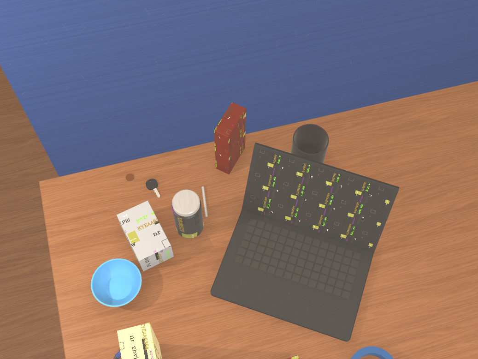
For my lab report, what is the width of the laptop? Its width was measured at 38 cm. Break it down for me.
Real size = 38.0 cm (your figure)
No estimate is needed, so the answer is 38.0 cm.
